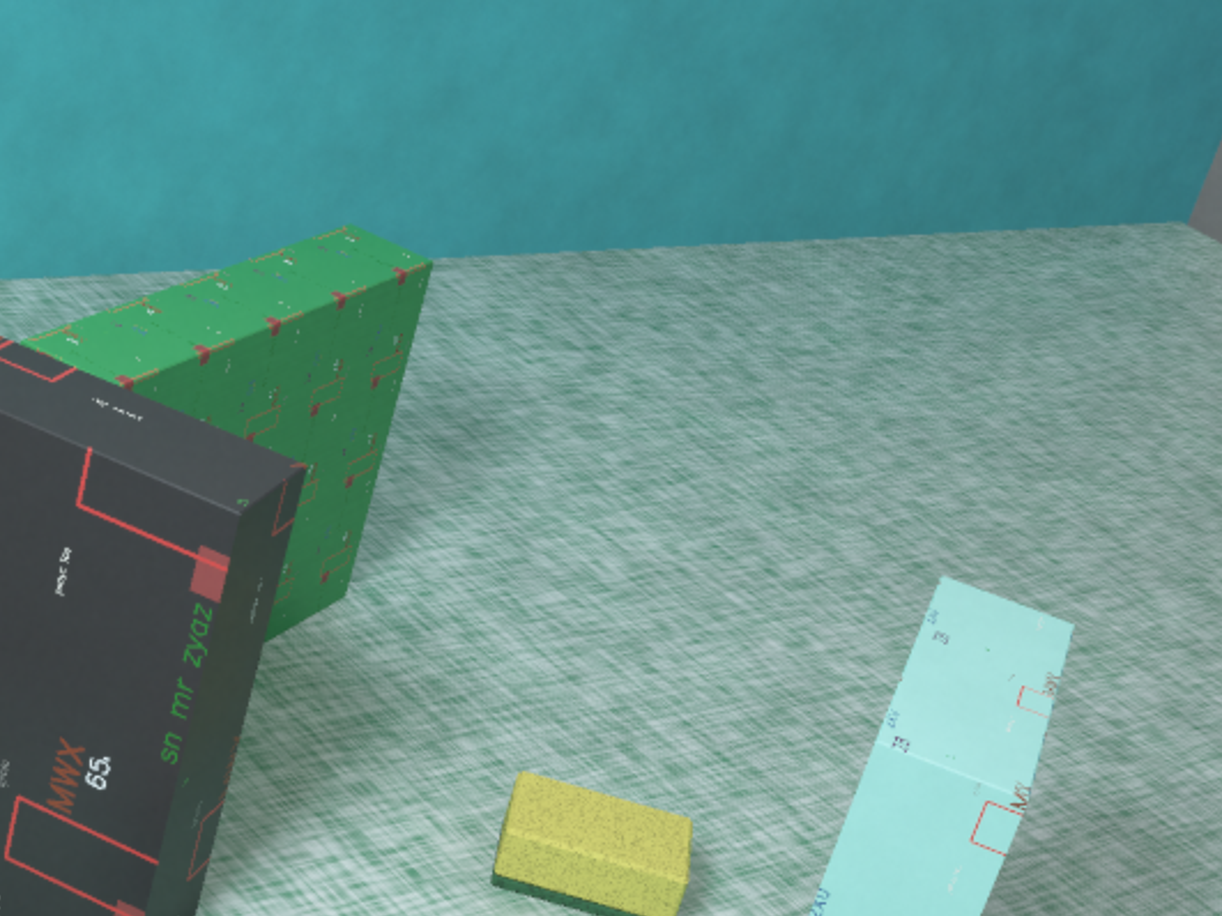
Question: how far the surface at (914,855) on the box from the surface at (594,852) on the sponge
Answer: about 247 mm

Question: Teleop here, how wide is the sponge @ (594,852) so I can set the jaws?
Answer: about 59 mm

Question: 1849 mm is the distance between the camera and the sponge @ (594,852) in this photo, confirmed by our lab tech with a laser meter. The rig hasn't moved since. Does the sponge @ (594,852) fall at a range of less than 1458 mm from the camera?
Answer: no

